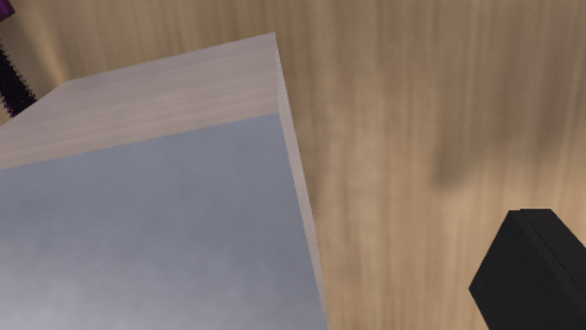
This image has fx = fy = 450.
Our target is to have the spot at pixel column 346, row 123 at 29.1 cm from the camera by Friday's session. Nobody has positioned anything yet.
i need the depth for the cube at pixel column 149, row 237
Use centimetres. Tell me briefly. The distance from the camera to the cube at pixel column 149, row 237 is 6.3 cm.
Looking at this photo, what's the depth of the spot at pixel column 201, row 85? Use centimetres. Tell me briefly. In camera coordinates, the spot at pixel column 201, row 85 has a depth of 7.4 cm.
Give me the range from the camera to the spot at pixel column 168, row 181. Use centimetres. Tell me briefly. The depth of the spot at pixel column 168, row 181 is 5.9 cm.
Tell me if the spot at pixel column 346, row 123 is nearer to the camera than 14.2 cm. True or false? True
